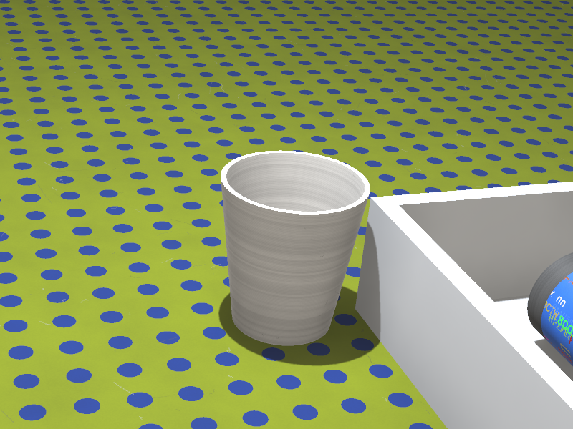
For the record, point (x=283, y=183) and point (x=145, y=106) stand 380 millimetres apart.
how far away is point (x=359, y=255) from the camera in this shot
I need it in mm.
855 millimetres.
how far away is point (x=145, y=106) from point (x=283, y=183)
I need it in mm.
380 millimetres.
